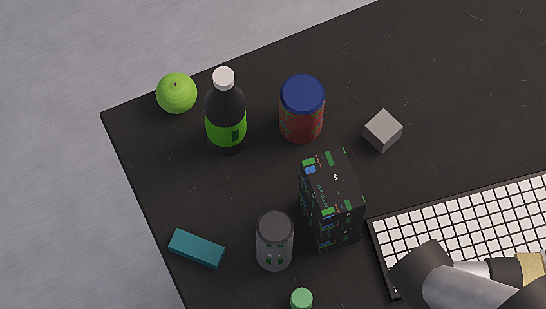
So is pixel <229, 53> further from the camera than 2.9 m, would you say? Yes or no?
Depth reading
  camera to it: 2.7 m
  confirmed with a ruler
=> no
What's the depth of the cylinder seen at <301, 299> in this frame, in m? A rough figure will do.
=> 2
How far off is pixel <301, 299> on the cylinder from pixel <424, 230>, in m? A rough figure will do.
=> 0.2
